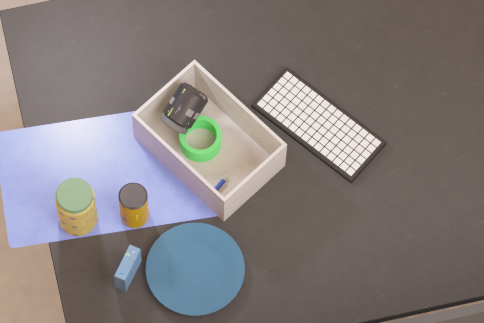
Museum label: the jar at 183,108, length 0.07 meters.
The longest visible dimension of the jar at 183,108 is 0.07 meters.
